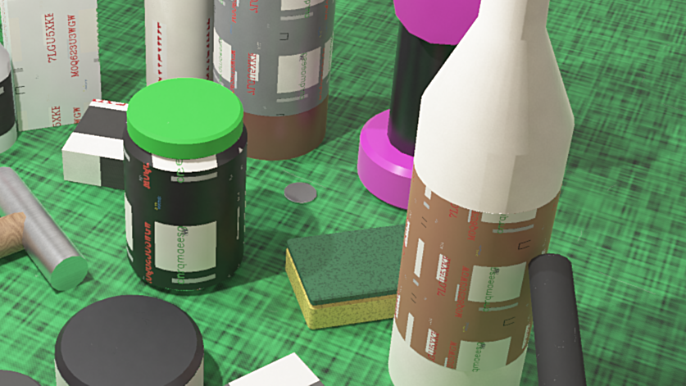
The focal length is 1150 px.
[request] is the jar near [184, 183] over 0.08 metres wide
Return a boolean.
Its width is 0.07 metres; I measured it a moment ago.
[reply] false
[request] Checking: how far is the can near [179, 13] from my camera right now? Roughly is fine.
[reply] 0.79 metres
